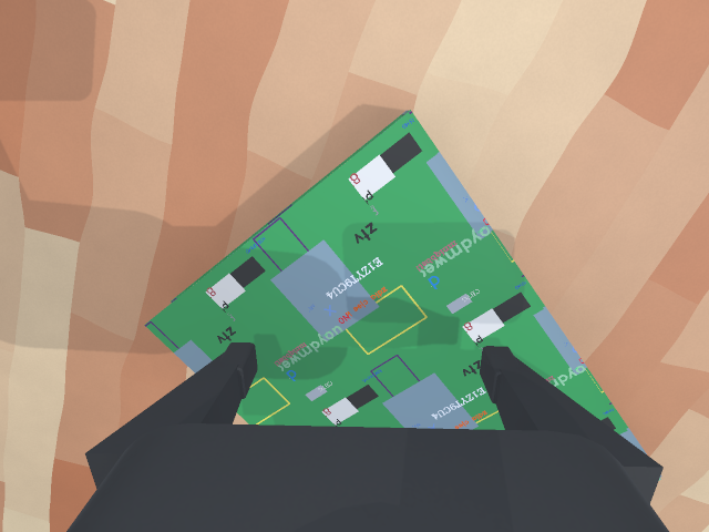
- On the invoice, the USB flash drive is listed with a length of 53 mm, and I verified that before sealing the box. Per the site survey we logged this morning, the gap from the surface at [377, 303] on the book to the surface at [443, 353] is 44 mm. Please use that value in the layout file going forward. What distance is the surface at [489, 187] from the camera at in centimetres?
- 19.9 centimeters.
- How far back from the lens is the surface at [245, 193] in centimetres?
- Depth: 20.7 centimeters.
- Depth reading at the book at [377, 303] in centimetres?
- 19.4 centimeters.
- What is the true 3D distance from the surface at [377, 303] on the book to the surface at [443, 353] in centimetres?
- That's given as 4.4 centimeters.
